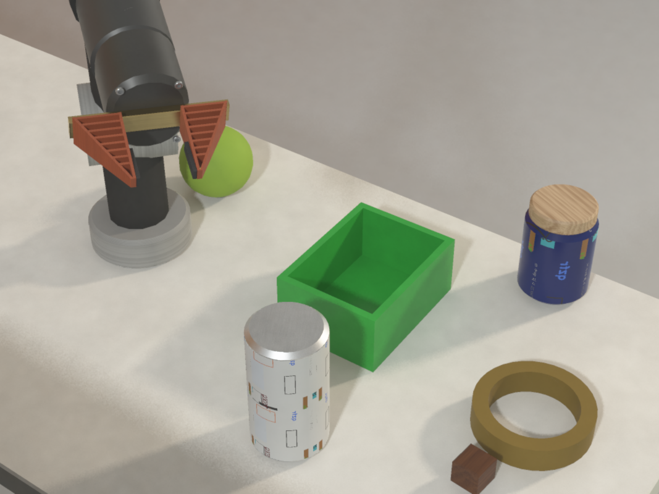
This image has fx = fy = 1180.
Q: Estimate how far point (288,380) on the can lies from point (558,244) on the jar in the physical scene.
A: Roughly 30.6 cm.
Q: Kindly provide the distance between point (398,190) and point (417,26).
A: Roughly 80.9 cm.
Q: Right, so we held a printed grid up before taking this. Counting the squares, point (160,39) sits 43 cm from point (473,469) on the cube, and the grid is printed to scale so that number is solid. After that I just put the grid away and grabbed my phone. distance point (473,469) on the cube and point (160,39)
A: 43 cm.
